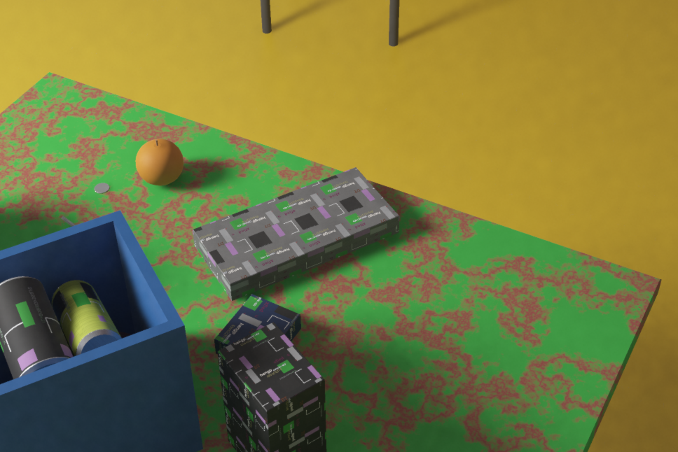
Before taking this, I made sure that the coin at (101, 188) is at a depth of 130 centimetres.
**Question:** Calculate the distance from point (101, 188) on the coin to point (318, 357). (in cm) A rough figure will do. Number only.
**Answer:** 35

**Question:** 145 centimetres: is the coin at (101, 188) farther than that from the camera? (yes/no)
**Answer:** No.

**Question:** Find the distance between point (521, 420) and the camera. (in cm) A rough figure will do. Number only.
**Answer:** 107

